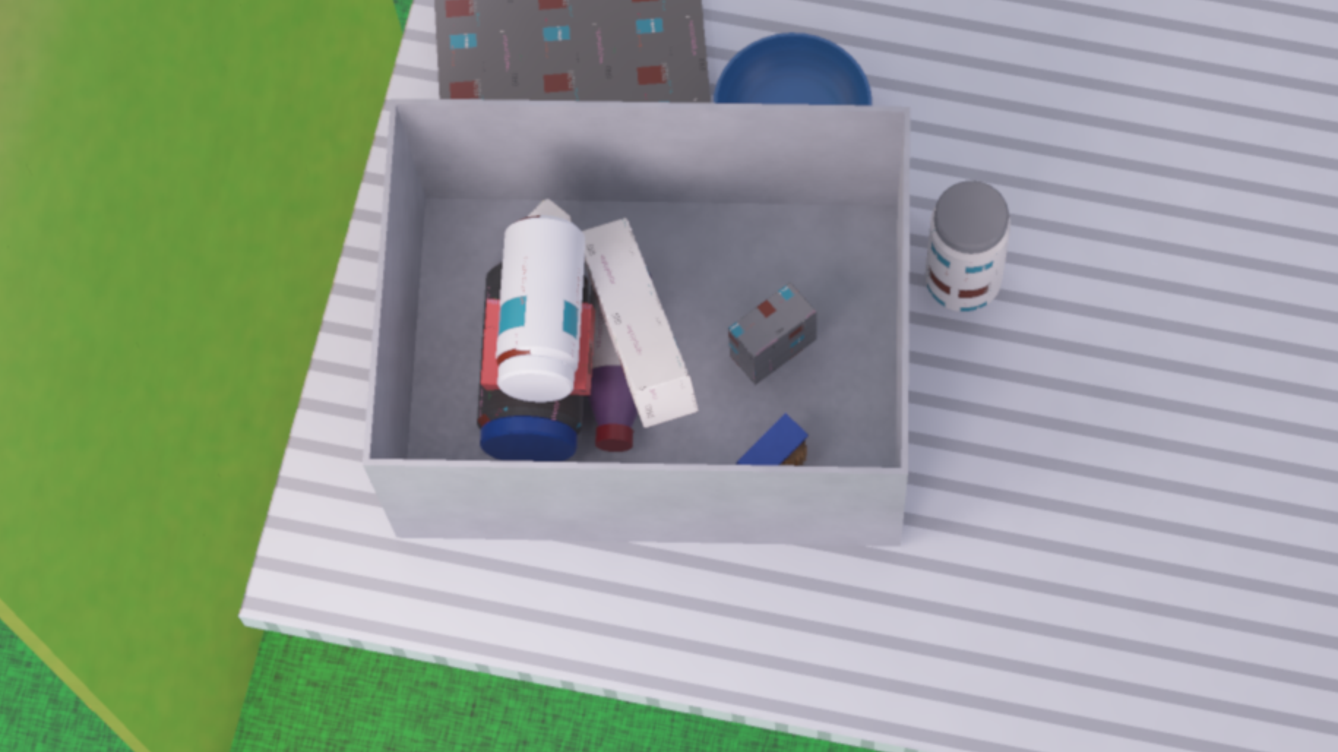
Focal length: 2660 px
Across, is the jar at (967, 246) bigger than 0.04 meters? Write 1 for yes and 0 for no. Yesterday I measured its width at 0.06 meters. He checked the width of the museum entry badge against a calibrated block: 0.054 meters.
1.
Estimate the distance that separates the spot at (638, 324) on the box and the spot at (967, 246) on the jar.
About 0.26 meters.
